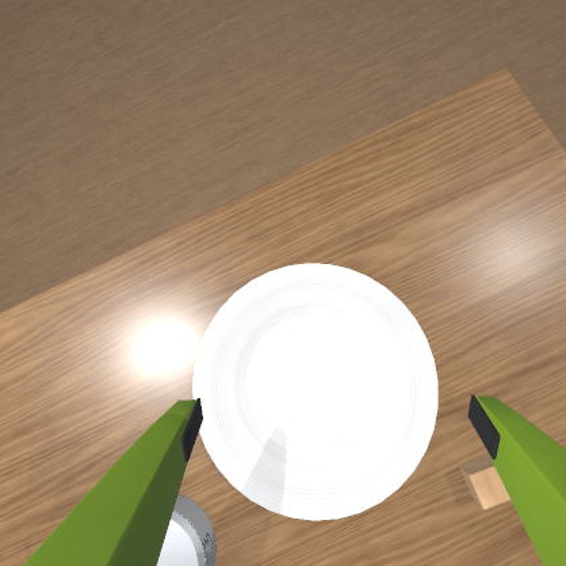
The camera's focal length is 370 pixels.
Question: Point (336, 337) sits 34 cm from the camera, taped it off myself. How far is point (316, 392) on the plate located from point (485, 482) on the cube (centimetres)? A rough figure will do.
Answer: Going straight from point (316, 392) on the plate to point (485, 482) on the cube covers 15 cm.

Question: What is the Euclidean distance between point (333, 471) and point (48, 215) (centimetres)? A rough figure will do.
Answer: Straight-line distance, point (333, 471) to point (48, 215): 151 cm.

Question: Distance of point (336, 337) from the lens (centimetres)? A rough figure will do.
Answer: The depth of point (336, 337) is 34 cm.

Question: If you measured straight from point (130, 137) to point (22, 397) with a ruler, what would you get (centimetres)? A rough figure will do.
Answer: Point (130, 137) and point (22, 397) are 130 cm apart.

